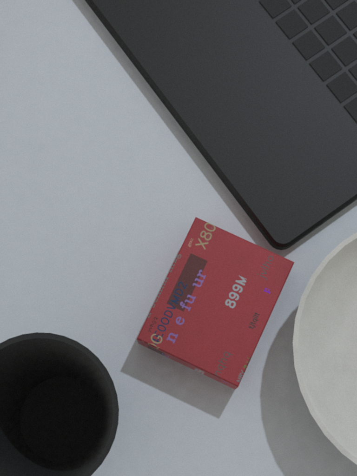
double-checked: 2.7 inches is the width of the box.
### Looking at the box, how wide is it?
2.7 inches

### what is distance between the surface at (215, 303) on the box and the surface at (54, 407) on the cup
~4.8 inches

